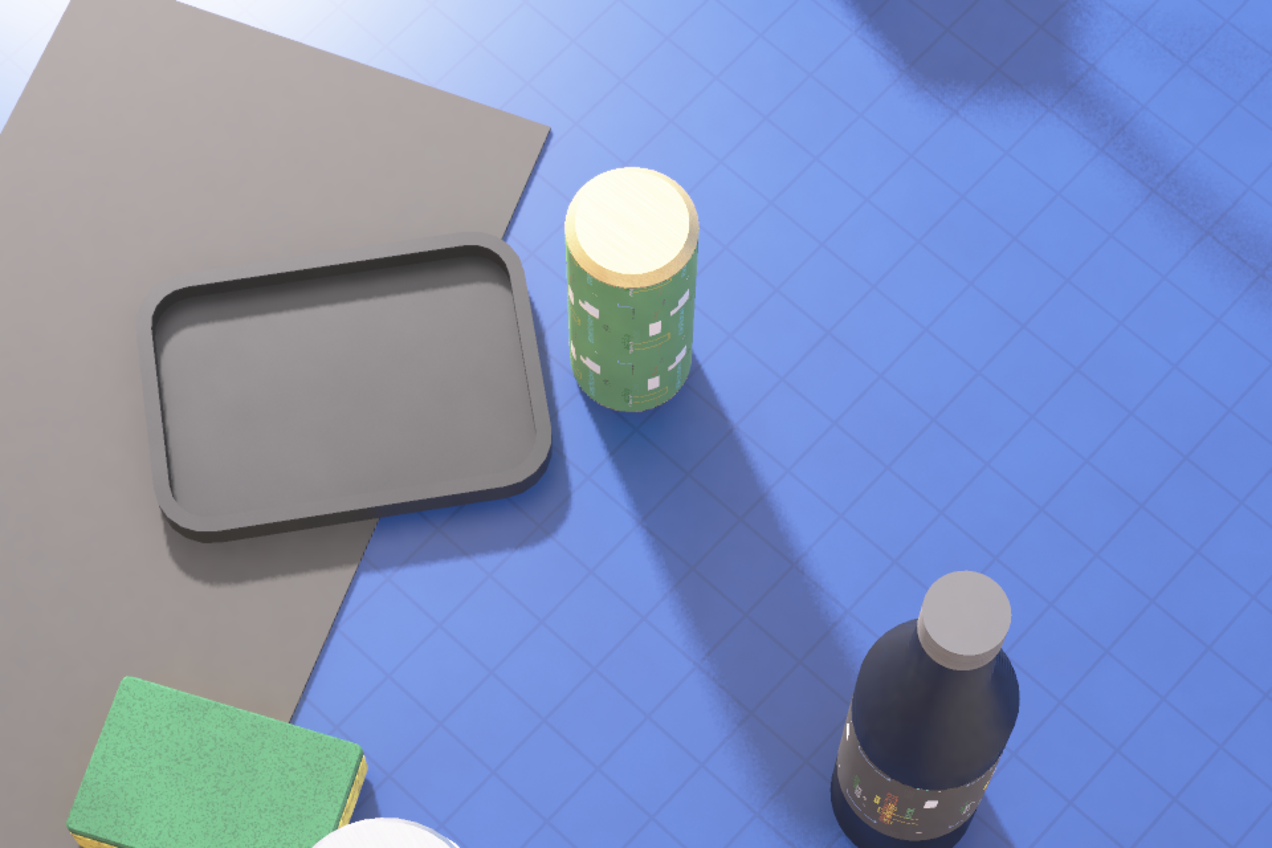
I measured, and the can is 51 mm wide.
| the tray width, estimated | 169 mm |
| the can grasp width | 51 mm |
